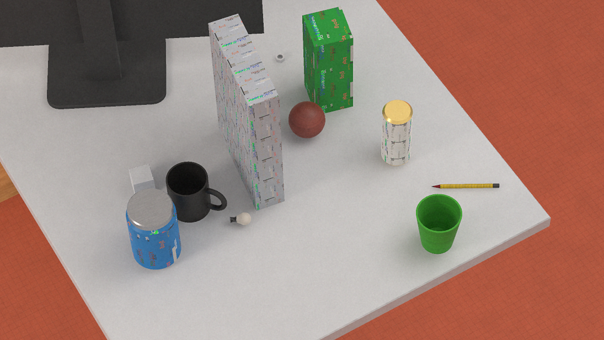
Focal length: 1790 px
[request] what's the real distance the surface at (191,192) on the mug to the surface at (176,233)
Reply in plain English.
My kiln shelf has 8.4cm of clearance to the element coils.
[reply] roughly 15cm
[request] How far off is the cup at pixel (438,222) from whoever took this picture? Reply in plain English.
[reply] Maybe 311cm.
